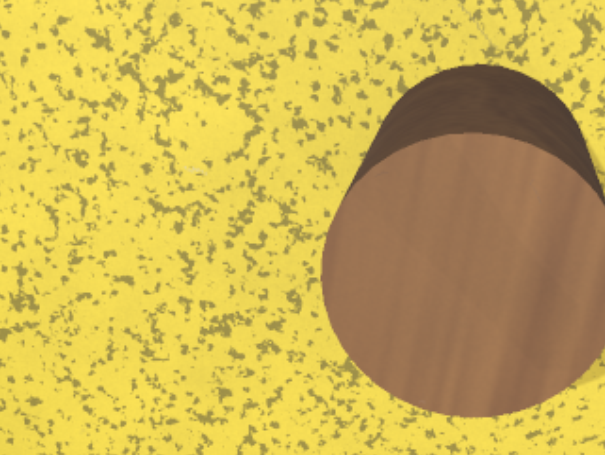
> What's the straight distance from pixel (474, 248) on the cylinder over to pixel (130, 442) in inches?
5.1 in
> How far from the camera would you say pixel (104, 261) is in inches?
9.2 in
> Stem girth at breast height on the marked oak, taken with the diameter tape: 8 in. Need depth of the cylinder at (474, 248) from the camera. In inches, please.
5.9 in
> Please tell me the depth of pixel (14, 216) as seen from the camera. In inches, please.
9.2 in
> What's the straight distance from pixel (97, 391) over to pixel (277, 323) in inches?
1.9 in
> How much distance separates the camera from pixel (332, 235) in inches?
6 in
